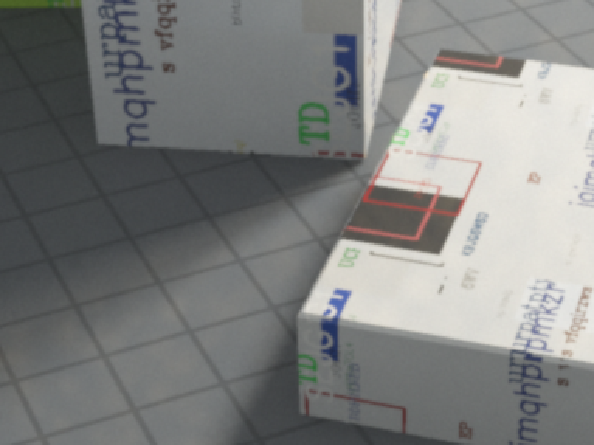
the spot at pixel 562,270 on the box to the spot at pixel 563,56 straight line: 0.116 meters
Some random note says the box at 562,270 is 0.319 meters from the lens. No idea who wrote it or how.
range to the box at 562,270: 0.293 meters
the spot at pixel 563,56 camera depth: 0.398 meters
